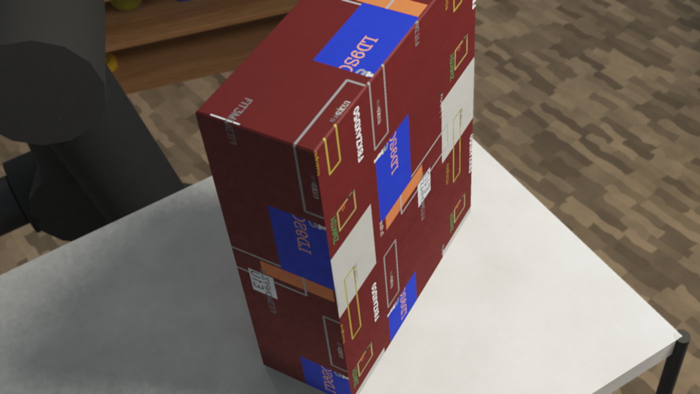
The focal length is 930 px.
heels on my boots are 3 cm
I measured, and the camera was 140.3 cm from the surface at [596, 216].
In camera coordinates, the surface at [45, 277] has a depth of 44.4 cm.
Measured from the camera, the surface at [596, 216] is 140.3 cm away.
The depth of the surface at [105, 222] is 71.5 cm.
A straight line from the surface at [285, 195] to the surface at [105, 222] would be 44.7 cm long.
